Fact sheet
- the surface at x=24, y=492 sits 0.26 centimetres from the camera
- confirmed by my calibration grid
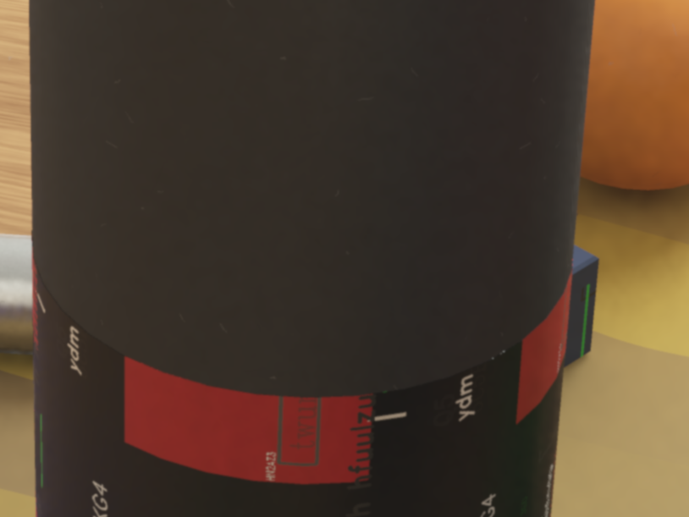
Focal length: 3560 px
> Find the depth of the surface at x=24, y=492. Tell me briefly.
That 0.26 centimetres doesn't fit this picture. I'd estimate 77.1 centimetres.
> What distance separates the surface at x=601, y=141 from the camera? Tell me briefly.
Close to 84.8 centimetres.
